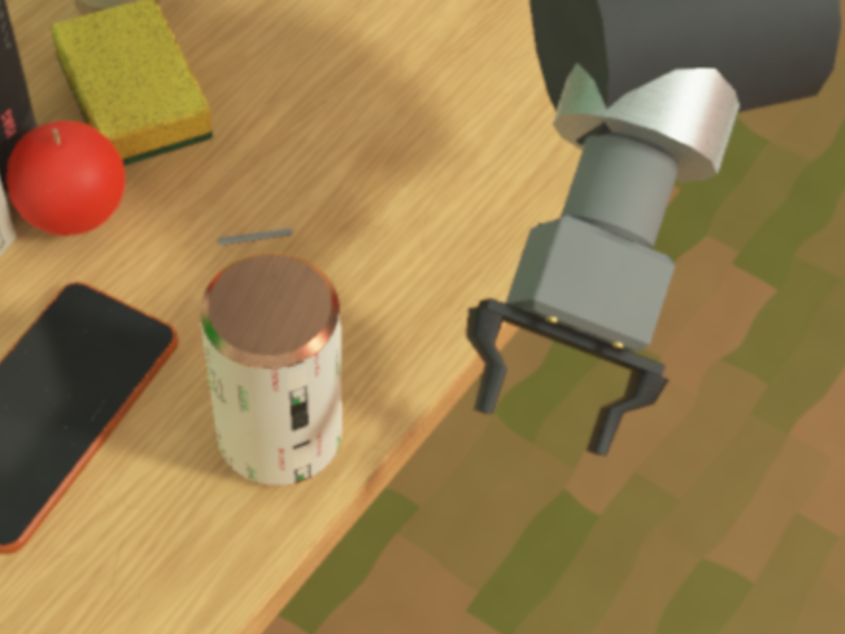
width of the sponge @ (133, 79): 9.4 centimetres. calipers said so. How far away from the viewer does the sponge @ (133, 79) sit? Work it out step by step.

Actual size ≈ 9.4 cm, as given
Endpoints: (79, 104), (185, 58)
Size in the image = sqrt((185 - 79)^2 + (104 - 58)^2) = 116 px
Focal length ≈ 1550 px
Depth = focal length * actual size / size in the image = 1550 * 9.4 / 116 = 125.6 cm
